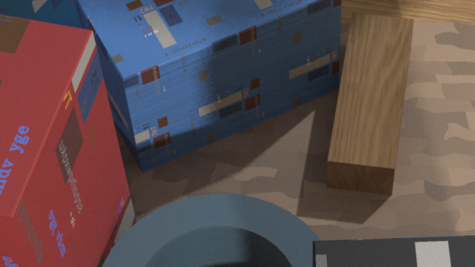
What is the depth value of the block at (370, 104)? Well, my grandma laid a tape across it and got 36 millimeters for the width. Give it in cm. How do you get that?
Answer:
Actual span = 3.6 cm (given)
Edge pixels: (337, 99), (403, 107)
Apparent span = √((403 − 337)² + (107 − 99)²) = 66 px
Focal length ≈ 1190 px
Distance = focal length × actual span ÷ apparent span = 1190 × 3.6 ÷ 66 = 64.9 cm
